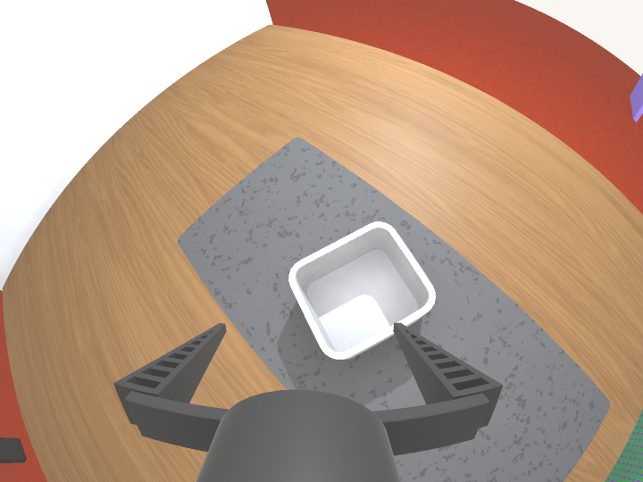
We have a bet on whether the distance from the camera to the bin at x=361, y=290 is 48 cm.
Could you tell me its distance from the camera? 29.6 cm.
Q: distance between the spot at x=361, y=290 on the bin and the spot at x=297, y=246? That's roughly 9.3 cm.
